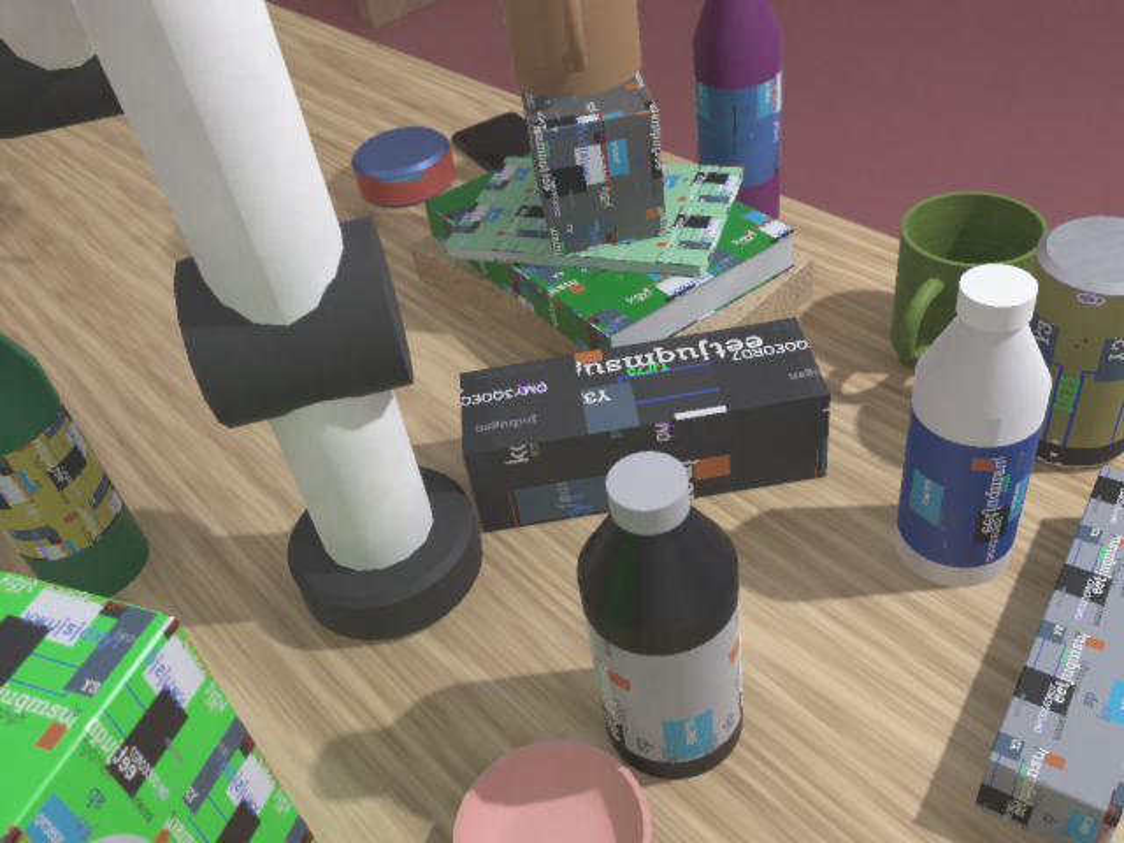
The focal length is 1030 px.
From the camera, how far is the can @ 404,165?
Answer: ~850 millimetres
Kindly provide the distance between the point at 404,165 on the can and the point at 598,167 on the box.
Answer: ~282 millimetres
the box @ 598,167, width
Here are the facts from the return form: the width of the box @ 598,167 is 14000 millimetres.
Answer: Roughly 76 millimetres. The 14000 millimetres figure must have the wrong number or unit.
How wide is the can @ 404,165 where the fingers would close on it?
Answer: ~82 millimetres
